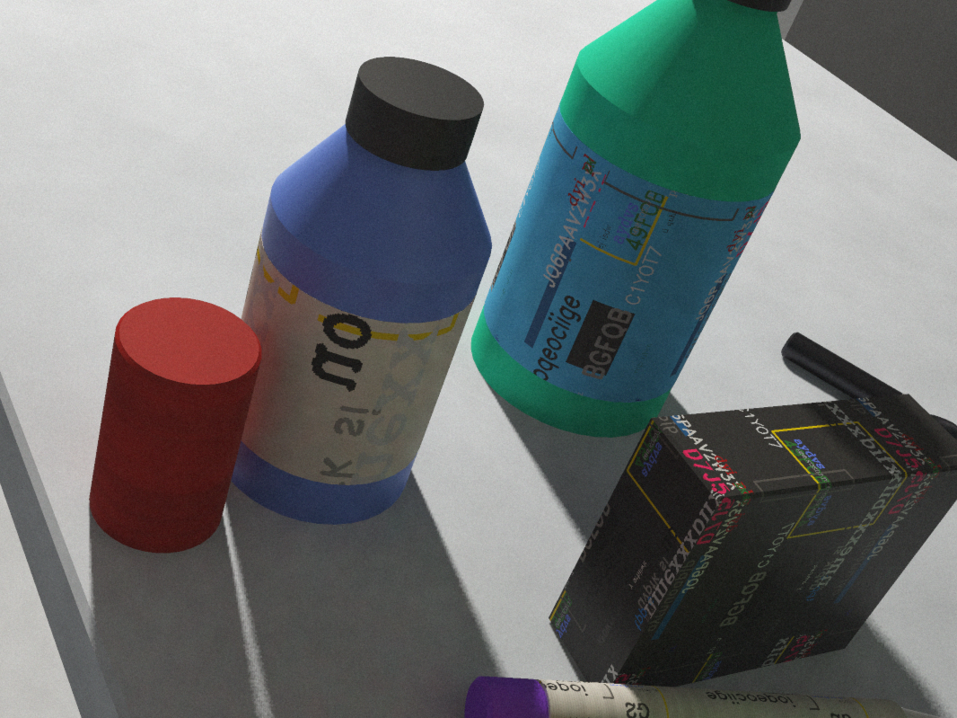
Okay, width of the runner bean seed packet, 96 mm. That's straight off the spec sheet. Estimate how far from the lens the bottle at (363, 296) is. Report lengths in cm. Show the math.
True size ≈ 5.4 cm
Opposite edges: (253, 265), (467, 316)
Size in pixels = √((467 - 253)² + (316 - 265)²) = 220 px
Focal length ≈ 1200 px
Depth = focal length × true size / size in pixels = 1200 × 5.4 / 220 = 29.5 cm
